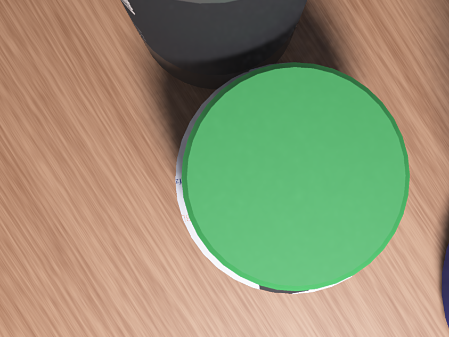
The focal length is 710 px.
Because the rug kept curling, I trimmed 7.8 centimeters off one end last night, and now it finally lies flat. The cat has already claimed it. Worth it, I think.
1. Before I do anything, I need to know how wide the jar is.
8.3 centimeters
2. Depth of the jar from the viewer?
24.2 centimeters
